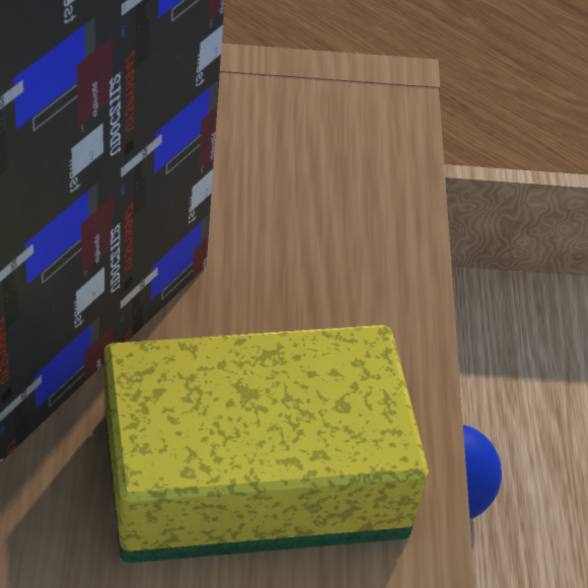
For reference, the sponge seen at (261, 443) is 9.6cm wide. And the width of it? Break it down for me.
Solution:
True span ≈ 9.6 cm (your figure)
So the width is 9.6 cm.
